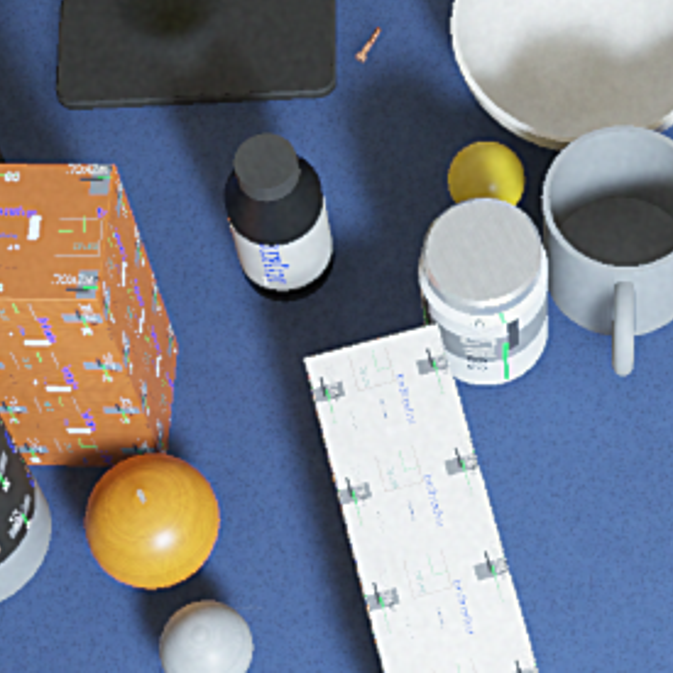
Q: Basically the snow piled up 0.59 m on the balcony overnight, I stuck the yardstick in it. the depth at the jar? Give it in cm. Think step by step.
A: Physical size ≈ 6.0 cm
Edges: (422, 291), (546, 291)
Apparent size = 546 - 422 = 124 px
Focal length ≈ 2340 px
Distance = focal length × physical size / apparent size = 2340 × 6.0 / 124 = 113.2 cm
